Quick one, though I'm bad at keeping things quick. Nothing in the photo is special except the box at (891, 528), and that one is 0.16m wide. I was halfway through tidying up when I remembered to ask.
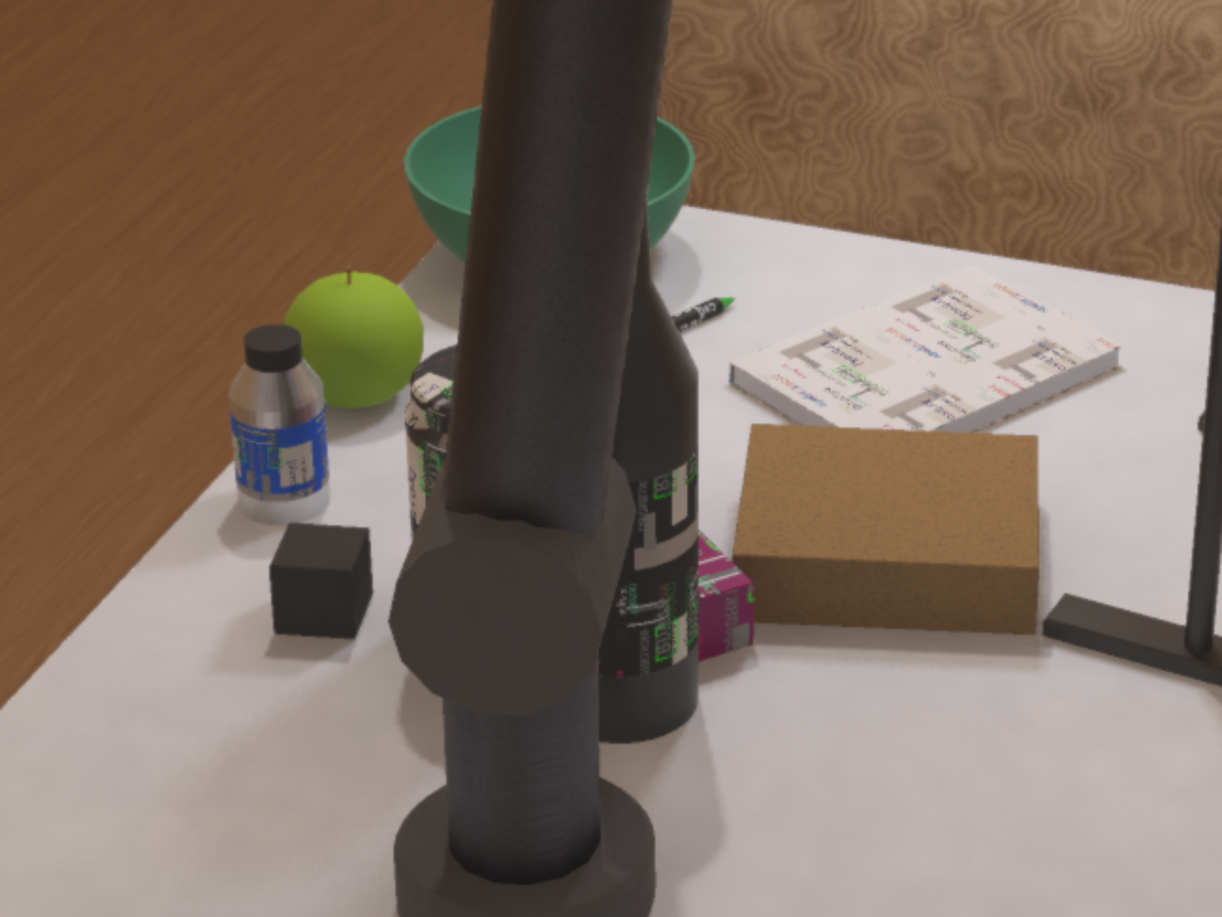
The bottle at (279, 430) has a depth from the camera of 1.71m.
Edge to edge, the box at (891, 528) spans 0.16m.
